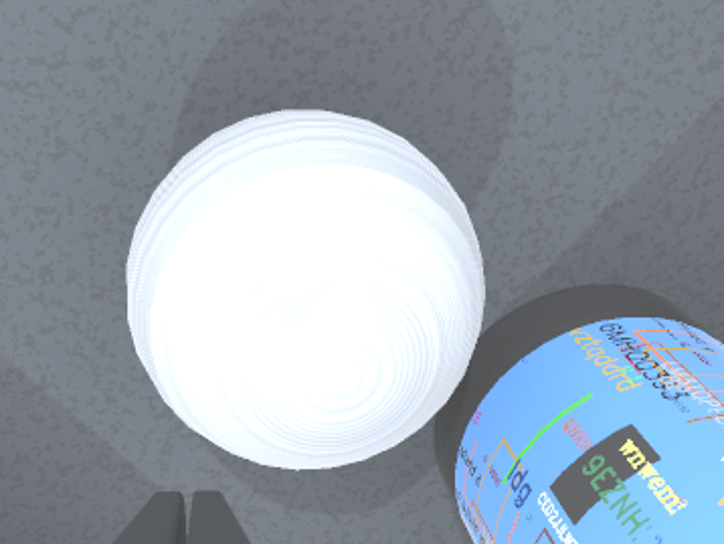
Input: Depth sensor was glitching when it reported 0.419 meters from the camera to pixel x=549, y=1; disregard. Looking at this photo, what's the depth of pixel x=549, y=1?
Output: Approx. 0.183 meters.
